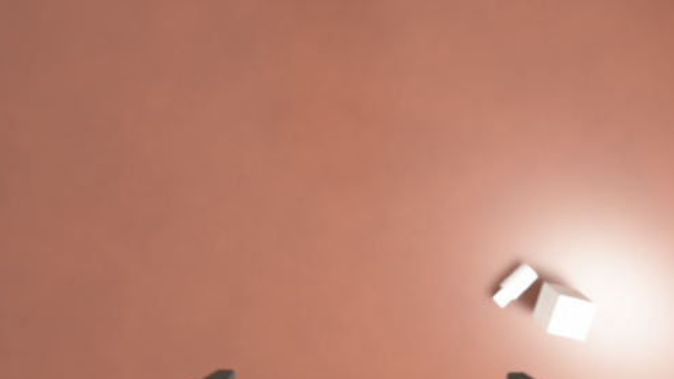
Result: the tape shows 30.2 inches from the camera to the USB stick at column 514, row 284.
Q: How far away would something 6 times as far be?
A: 181.2 inches
